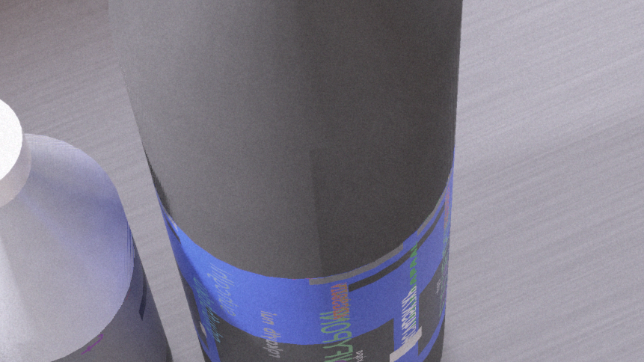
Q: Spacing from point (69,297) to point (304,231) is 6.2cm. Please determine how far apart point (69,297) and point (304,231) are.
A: I get 6.2cm.
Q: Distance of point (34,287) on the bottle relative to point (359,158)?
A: Straight line: 8.8cm.
